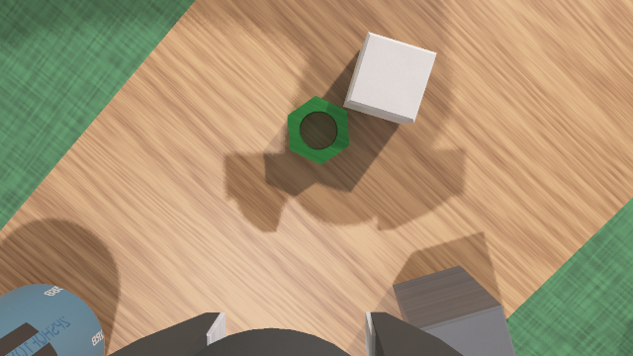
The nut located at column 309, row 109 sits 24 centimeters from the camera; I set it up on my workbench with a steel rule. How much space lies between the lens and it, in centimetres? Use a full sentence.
The camera is separated from the nut located at column 309, row 109 by 24 cm.
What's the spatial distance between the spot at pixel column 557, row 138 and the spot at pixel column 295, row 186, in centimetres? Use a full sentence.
The Euclidean distance from the spot at pixel column 557, row 138 to the spot at pixel column 295, row 186 measures 17.5 cm.
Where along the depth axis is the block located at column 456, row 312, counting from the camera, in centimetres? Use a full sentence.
In camera coordinates, the block located at column 456, row 312 has a depth of 21.1 cm.
